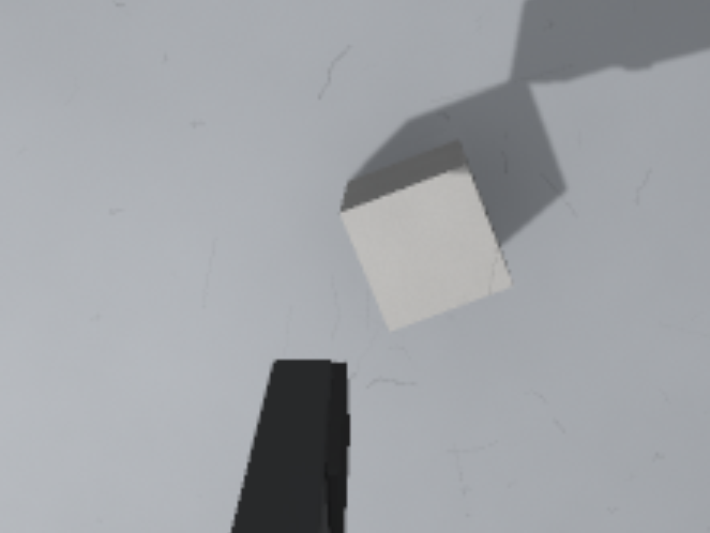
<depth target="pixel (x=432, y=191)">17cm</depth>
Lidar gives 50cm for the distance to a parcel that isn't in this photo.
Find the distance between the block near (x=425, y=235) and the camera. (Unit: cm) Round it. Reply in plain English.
17cm from the camera.
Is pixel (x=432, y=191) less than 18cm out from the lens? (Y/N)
Y
